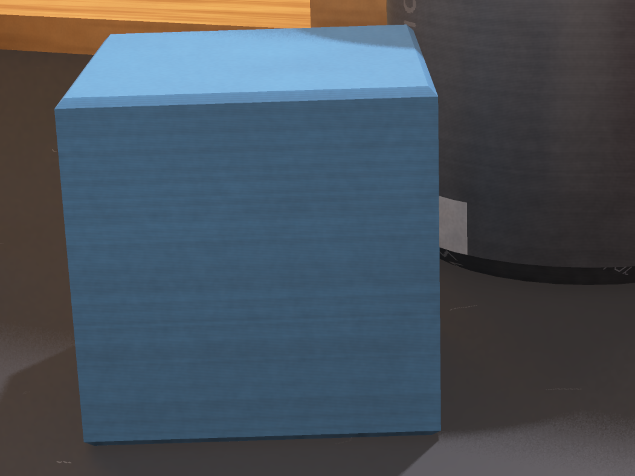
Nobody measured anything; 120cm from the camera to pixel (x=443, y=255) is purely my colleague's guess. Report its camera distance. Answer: Roughly 33.2cm from the viewpoint.
